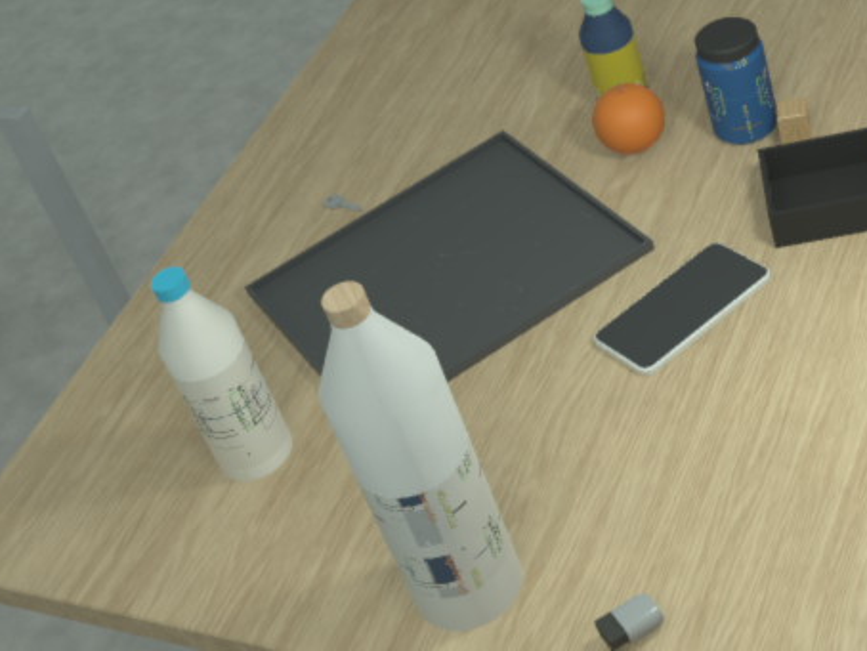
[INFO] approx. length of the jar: 12 centimeters.
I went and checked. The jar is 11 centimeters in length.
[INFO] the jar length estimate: 11 centimeters.
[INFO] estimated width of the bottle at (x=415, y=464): 8 centimeters.
